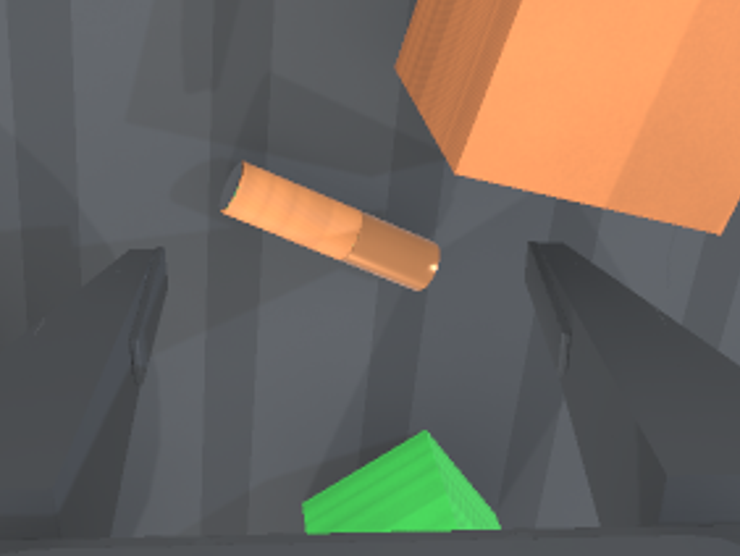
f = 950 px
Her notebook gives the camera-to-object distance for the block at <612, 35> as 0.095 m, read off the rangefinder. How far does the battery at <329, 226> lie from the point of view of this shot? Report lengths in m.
The camera is separated from the battery at <329, 226> by 0.132 m.

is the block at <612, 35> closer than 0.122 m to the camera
yes

